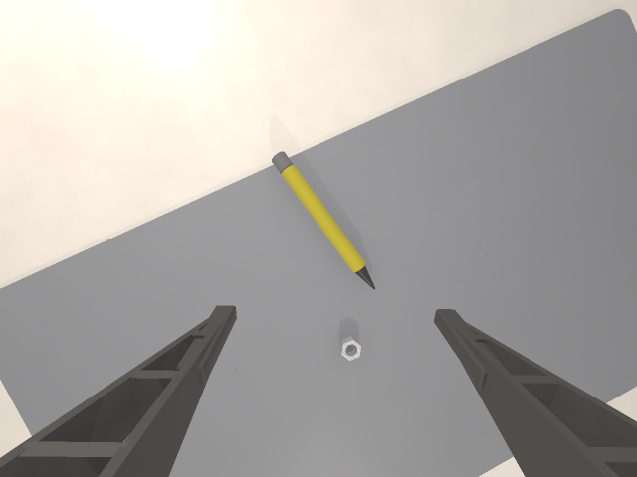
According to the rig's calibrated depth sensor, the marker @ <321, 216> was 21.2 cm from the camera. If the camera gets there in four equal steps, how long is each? 5.3 cm
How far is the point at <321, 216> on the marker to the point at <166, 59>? 18.7 cm
